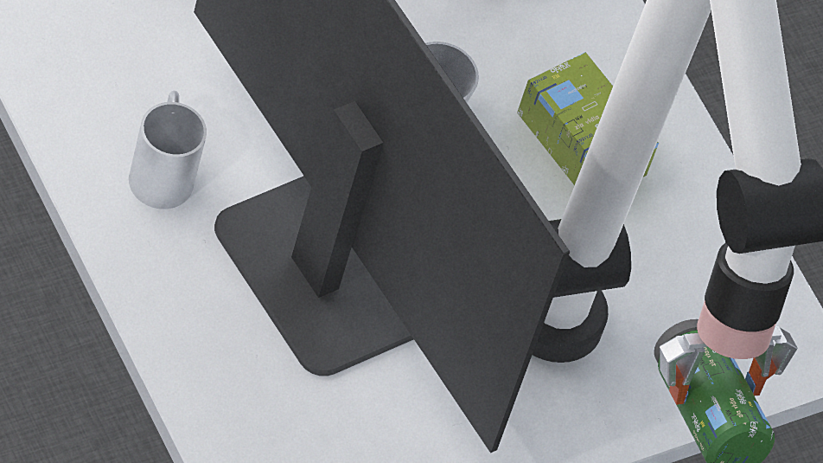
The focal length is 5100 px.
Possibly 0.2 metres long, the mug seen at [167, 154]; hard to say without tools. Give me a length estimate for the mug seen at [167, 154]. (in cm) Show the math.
Depth ≈ 527.0 cm
Opposite edges: (154, 207), (180, 103)
Span in the image = √((180 − 154)² + (207 − 103)²) = 107 px
Actual span = depth × span in the image / focal length = 527.0 × 107 / 5100 = 11.1 cm
